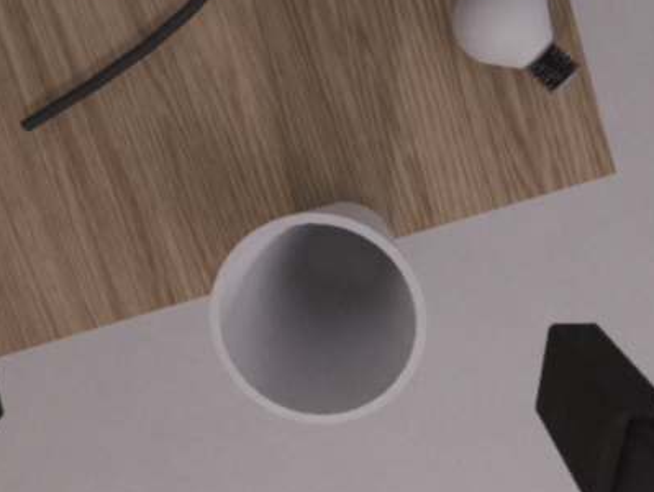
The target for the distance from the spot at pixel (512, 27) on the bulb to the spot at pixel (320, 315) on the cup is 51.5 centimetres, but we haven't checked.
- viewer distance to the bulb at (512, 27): 19.6 centimetres
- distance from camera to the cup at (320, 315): 22.9 centimetres
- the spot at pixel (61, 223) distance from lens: 27.8 centimetres
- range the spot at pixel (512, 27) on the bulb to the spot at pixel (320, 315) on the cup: 14.3 centimetres
